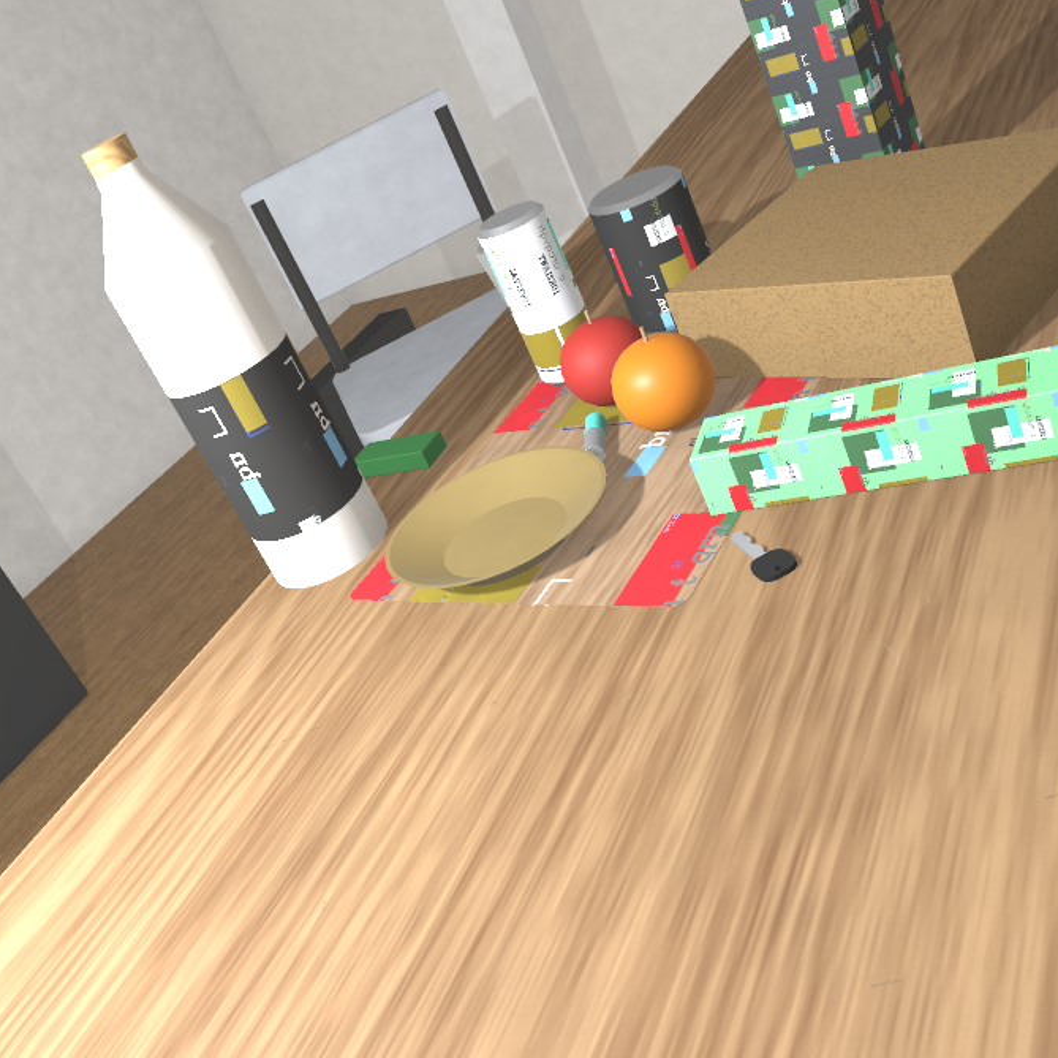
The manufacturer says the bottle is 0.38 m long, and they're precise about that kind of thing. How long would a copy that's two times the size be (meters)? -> 0.76
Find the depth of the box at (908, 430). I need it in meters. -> 0.713
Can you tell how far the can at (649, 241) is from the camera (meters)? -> 1.052
